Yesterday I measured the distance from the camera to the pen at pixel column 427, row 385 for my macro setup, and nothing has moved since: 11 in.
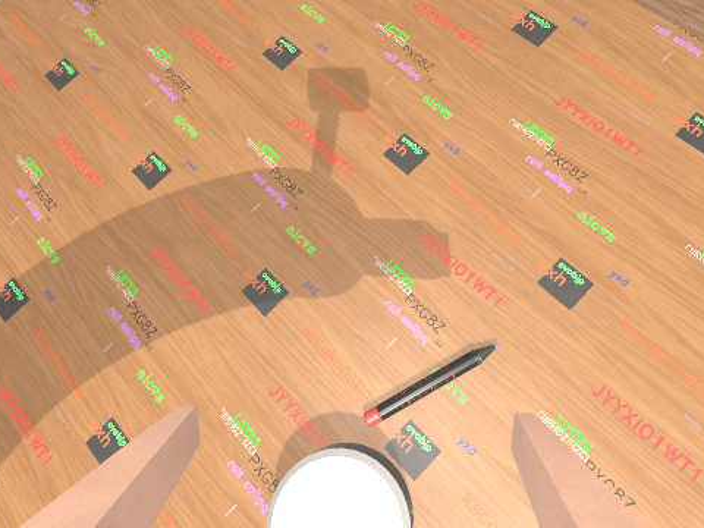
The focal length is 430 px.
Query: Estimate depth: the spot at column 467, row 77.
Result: 13.7 in
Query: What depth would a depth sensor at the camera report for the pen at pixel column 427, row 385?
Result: 11 in
